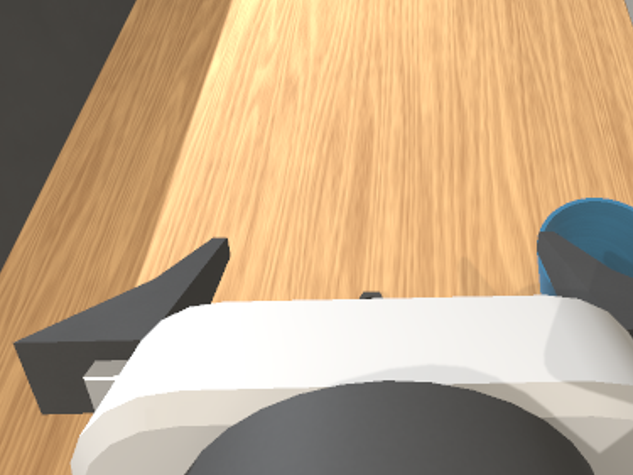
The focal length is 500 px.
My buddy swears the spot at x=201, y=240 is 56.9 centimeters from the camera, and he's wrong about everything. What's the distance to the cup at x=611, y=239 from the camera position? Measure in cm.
34.1
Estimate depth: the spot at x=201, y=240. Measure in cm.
53.5
